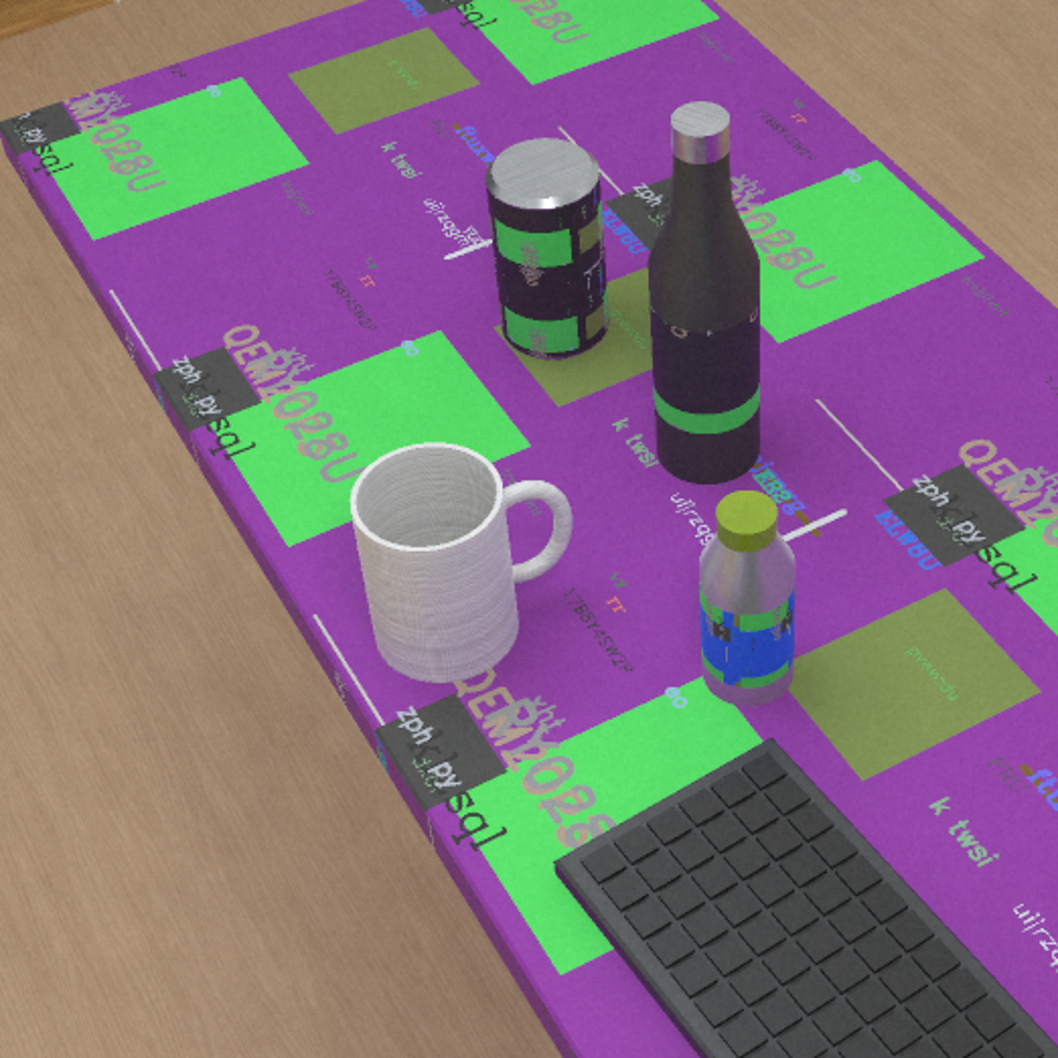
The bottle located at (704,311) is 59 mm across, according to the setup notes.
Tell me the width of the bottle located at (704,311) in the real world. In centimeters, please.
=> 5.9 cm
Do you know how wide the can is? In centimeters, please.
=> 6.4 cm
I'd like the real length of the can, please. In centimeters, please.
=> 13.4 cm.
